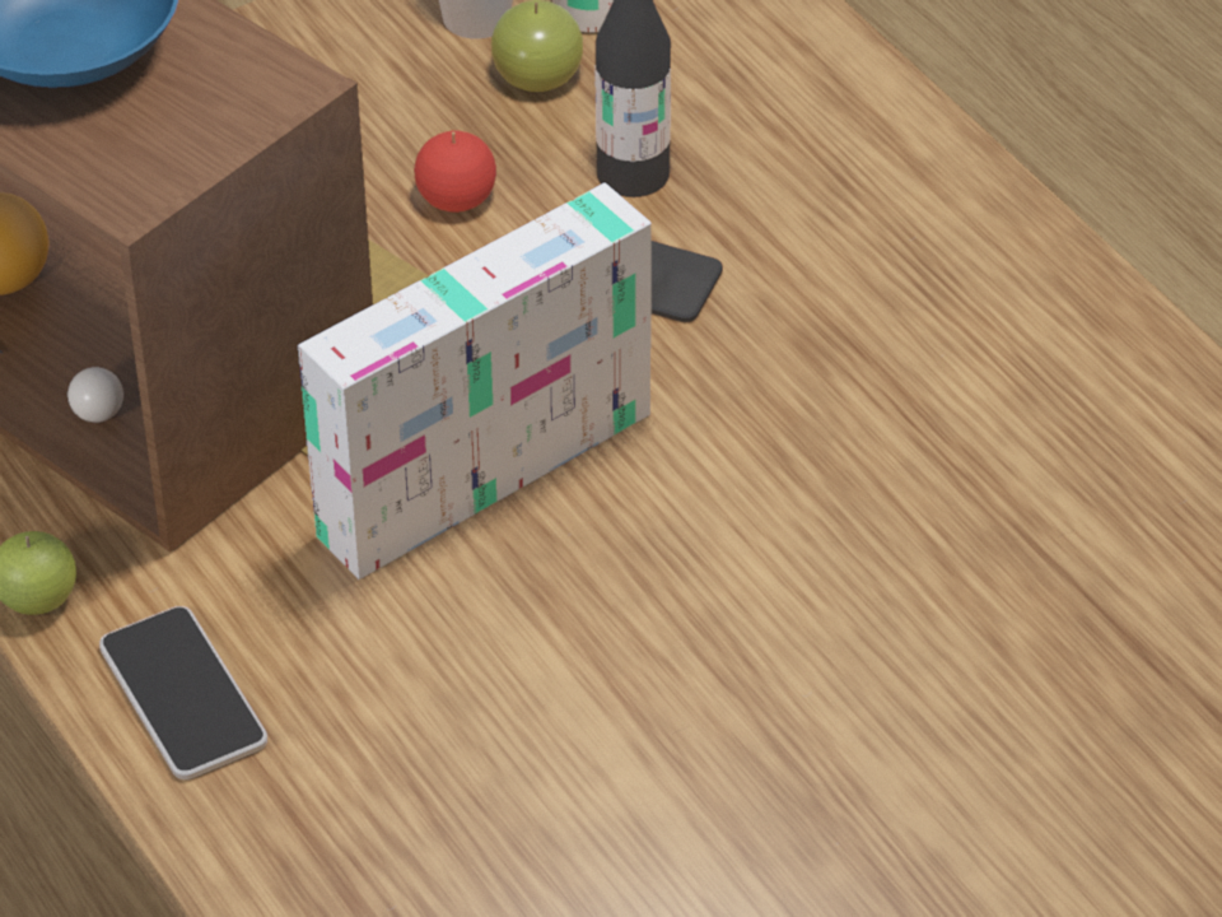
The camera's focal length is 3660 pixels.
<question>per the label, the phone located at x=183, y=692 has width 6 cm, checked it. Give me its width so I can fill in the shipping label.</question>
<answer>6 cm</answer>
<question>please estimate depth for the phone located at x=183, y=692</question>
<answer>Depth: 219 cm.</answer>
